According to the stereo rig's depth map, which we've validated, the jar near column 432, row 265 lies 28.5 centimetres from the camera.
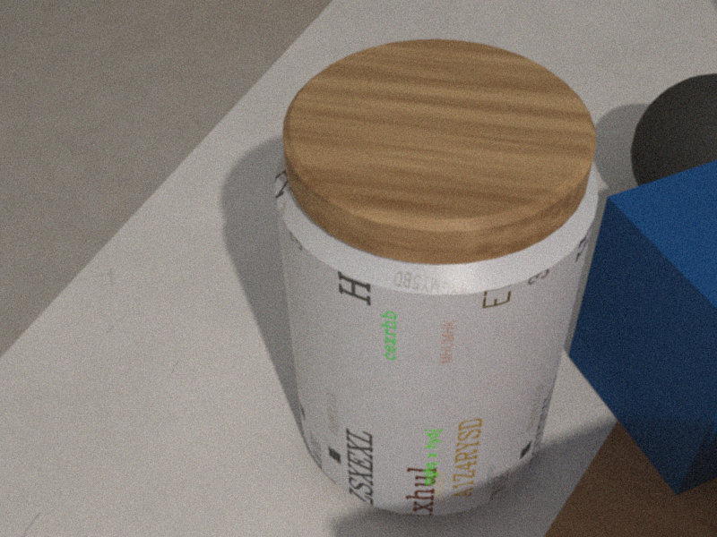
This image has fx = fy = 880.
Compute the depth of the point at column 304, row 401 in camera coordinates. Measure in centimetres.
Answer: 38.8
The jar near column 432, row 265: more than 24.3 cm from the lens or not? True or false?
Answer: true
